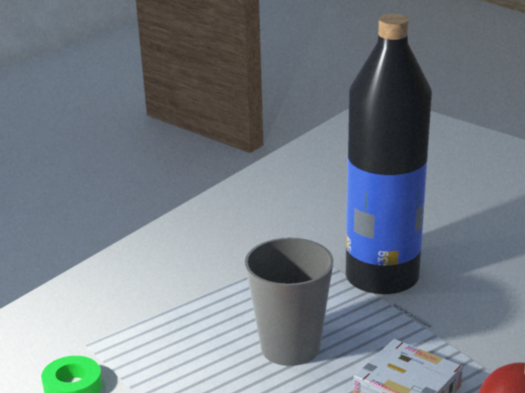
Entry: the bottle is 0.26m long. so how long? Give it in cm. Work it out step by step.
Actual size = 26.0 cm (as stated)
So the length is 26.0 cm.
